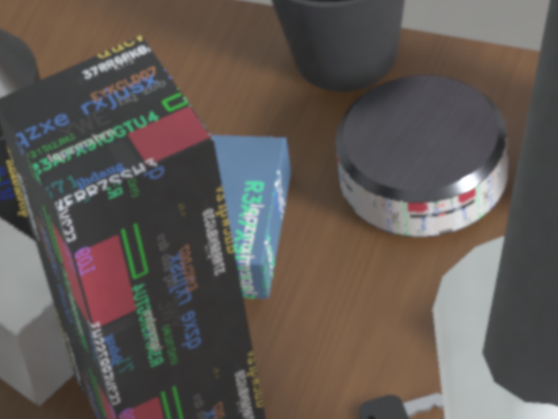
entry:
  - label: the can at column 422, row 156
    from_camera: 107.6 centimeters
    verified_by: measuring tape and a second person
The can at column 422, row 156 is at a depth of 107.6 centimeters.
